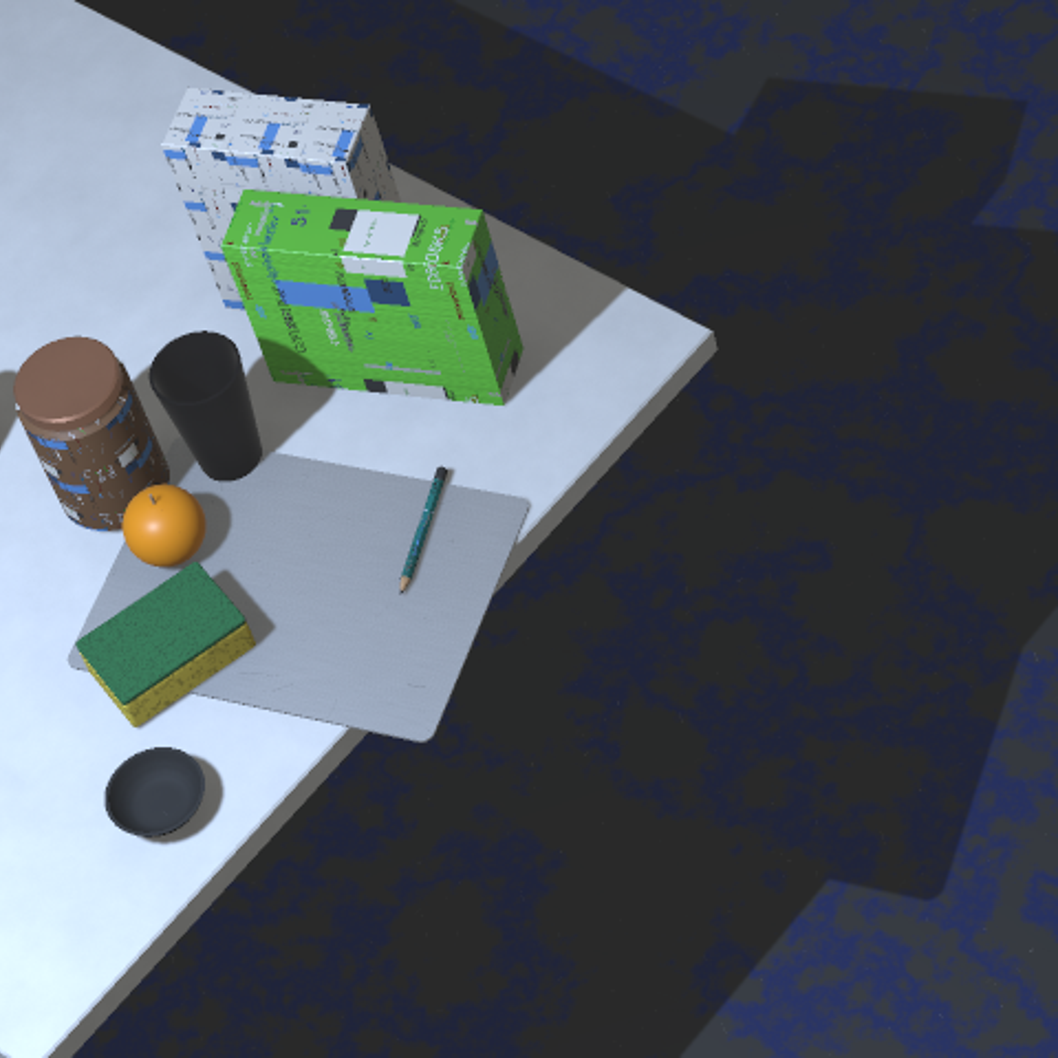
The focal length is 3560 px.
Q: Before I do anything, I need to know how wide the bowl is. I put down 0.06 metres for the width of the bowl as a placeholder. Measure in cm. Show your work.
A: Distance from the camera: about 261.7 cm
Opposite edges: (106, 792), (203, 792)
Size in pixels = 203 - 106 = 97 px
True size = distance from the camera * size in pixels / focal length = 261.7 * 97 / 3560 = 7.1 cm
